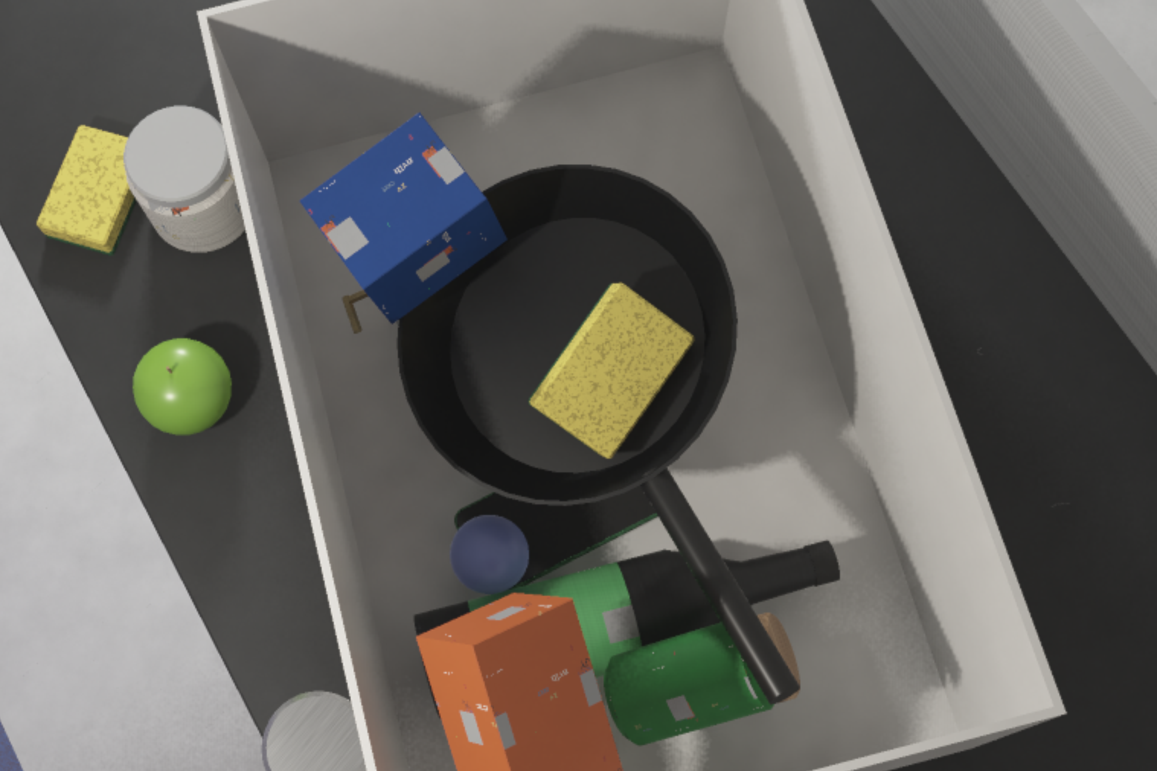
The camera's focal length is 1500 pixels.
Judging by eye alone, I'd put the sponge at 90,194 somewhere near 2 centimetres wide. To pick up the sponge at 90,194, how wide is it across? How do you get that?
Depth ≈ 122.5 cm
Edges: (58, 175), (133, 207)
Span in pixels = √((133 − 58)² + (207 − 175)²) = 82 px
Physical span = depth × span in pixels / focal length = 122.5 × 82 / 1500 = 6.7 cm
